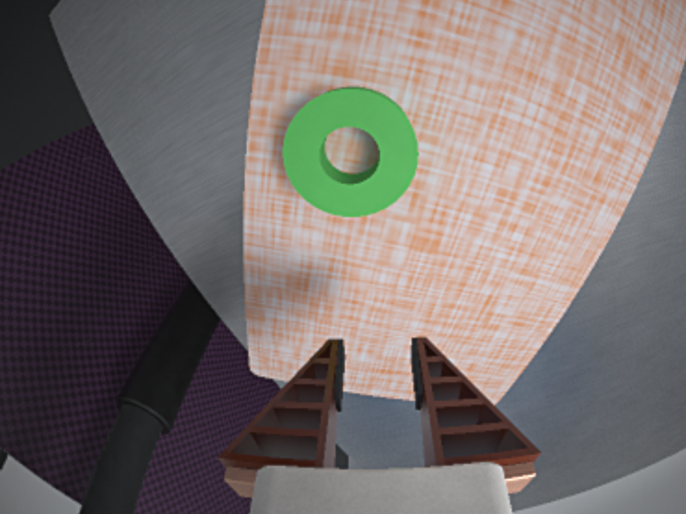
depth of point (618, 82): 139 millimeters
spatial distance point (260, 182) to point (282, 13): 103 millimeters
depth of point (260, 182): 207 millimeters
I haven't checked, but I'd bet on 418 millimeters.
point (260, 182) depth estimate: 207 millimeters
